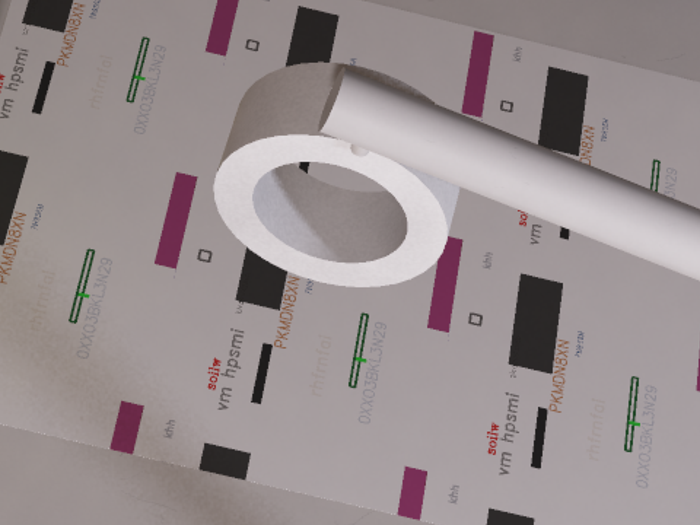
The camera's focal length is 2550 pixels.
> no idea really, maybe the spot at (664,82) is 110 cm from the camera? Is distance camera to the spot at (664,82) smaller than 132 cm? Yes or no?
yes
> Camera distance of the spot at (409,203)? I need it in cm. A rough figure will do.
~50 cm
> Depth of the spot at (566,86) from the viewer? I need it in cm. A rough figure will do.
~94 cm
